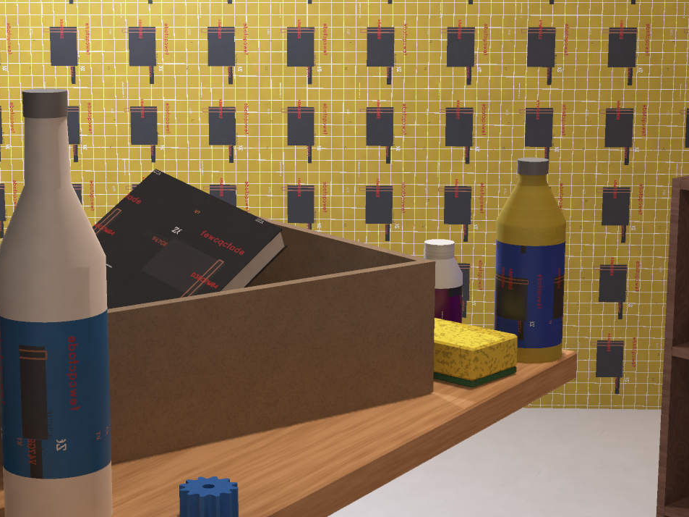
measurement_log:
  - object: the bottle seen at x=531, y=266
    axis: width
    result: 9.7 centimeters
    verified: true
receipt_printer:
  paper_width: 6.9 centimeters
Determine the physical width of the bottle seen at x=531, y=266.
9.7 centimeters.
